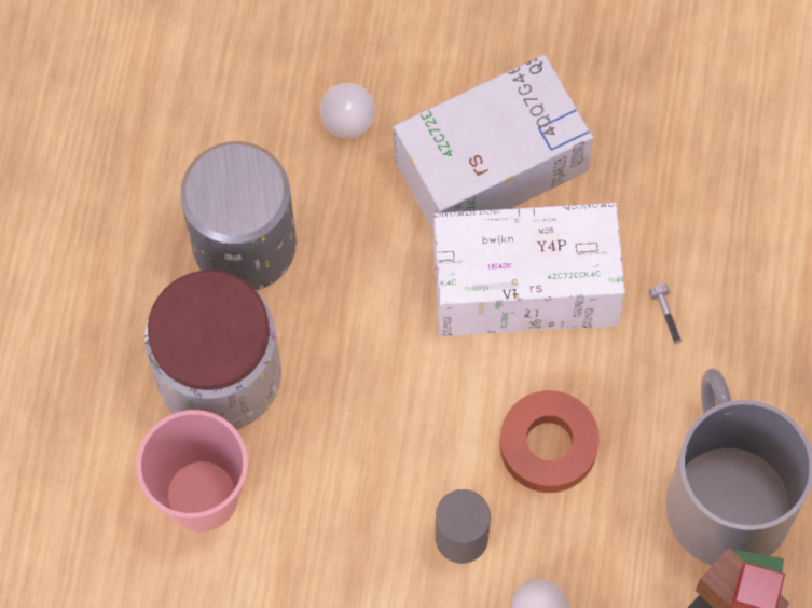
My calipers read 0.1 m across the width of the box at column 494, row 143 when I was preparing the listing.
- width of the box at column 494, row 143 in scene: 0.1 m.
